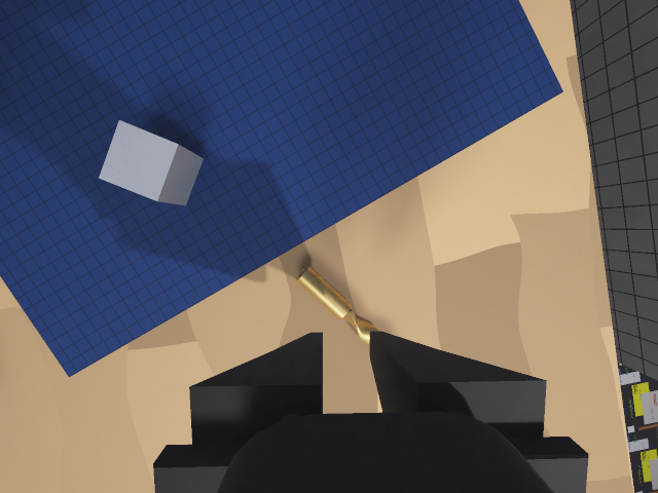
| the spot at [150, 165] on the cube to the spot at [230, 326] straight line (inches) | 4 |
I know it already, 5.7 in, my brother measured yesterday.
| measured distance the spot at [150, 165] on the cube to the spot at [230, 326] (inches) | 5.7 |
